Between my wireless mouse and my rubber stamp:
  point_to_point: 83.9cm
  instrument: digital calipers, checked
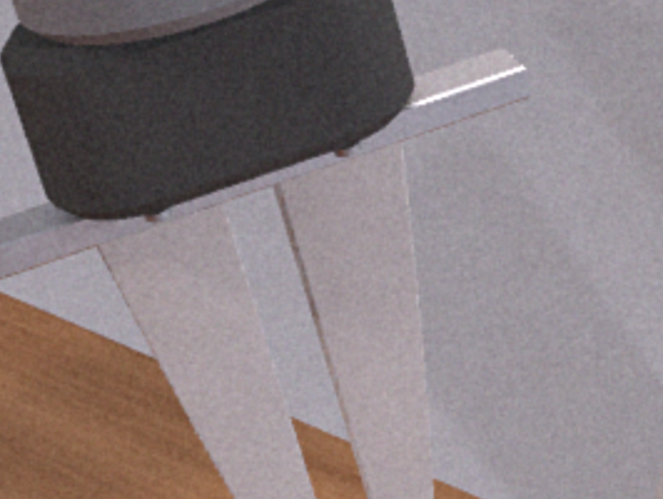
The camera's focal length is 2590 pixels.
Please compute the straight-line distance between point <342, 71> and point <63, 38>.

~4.6cm.

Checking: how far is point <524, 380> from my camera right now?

~204.5cm.

